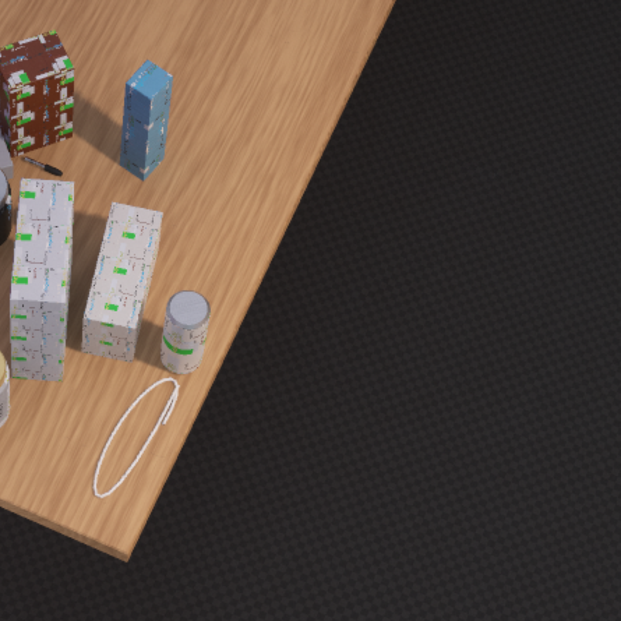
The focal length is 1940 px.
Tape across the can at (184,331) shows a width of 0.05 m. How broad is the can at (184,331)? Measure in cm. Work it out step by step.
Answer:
Real size = 5.0 cm (from the question)
Answer: 5.0 cm
